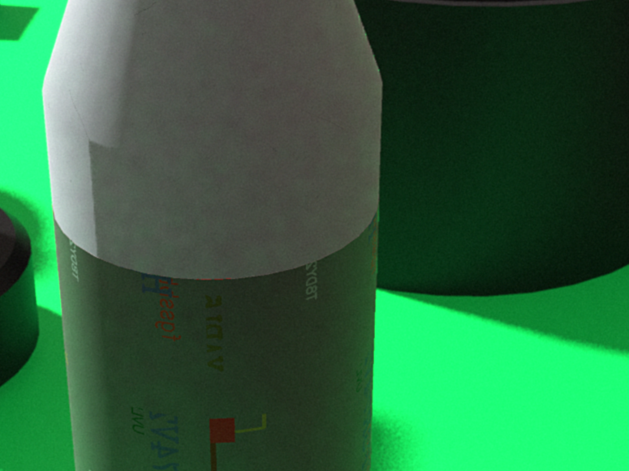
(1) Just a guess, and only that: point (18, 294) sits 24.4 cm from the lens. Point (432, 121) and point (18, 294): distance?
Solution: 12.5 cm
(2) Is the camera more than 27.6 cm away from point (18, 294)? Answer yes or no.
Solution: yes
